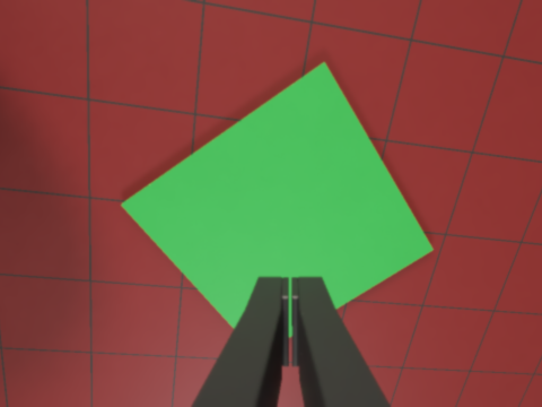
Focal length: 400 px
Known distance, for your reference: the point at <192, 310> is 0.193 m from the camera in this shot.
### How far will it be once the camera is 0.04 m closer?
0.153 m

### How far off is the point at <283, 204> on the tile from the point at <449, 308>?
0.106 m

